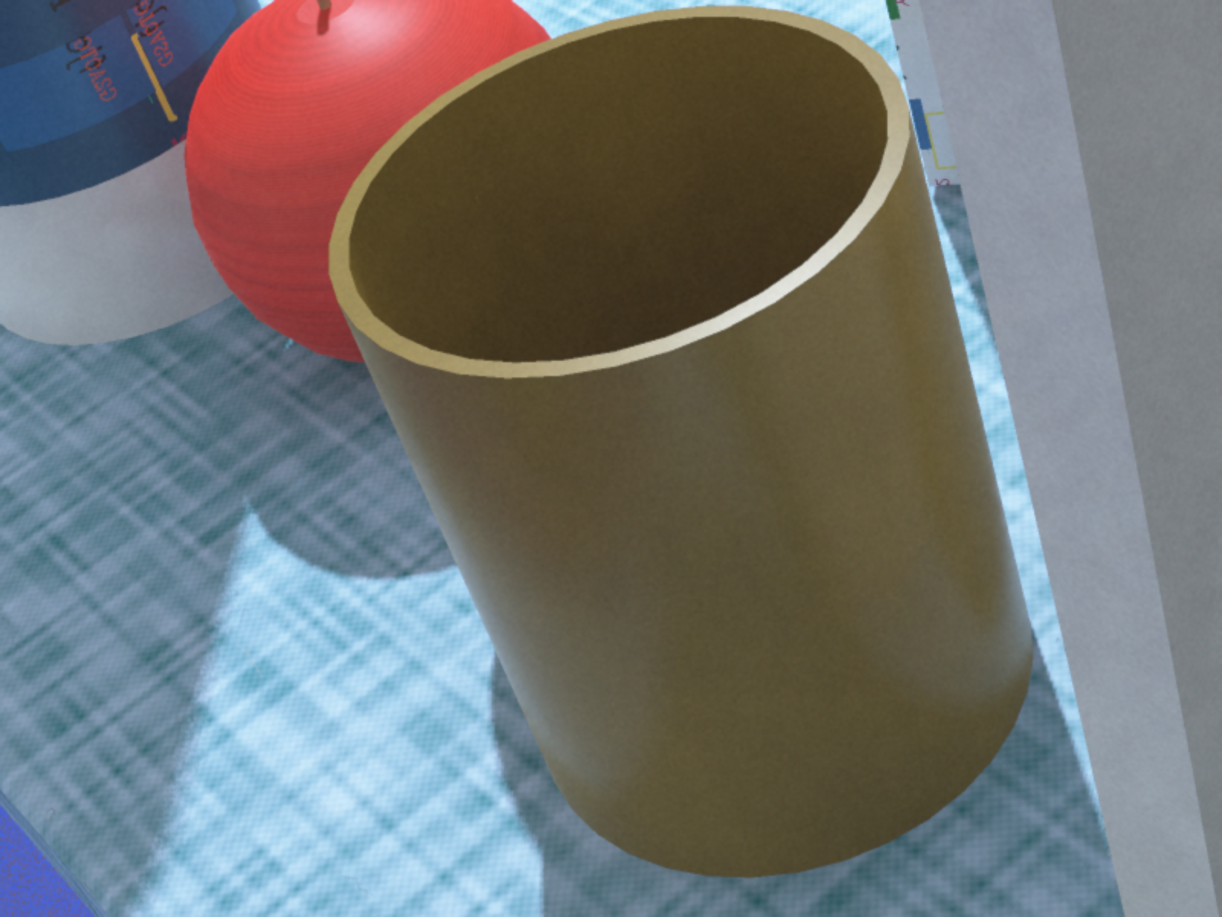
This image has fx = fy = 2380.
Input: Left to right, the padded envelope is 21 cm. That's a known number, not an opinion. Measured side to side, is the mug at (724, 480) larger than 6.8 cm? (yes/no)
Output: Yes.
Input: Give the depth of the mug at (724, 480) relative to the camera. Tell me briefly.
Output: About 32.2 cm from the camera.
